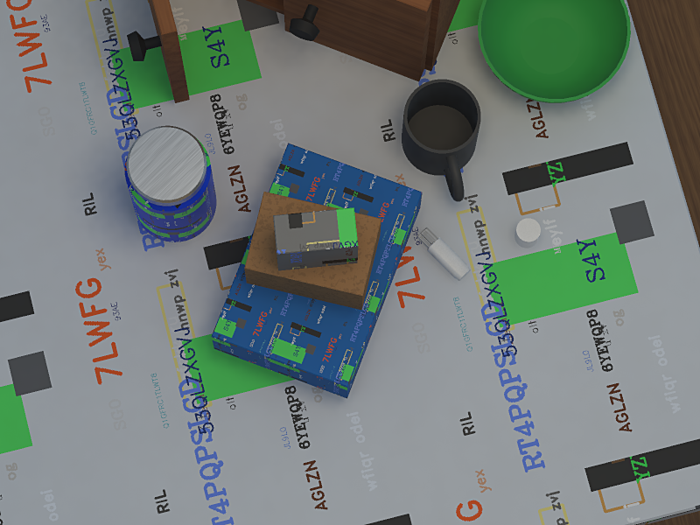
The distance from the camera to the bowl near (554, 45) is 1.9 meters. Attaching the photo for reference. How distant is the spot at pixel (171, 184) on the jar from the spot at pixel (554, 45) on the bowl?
Roughly 0.31 meters.

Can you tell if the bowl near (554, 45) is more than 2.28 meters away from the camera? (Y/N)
N.

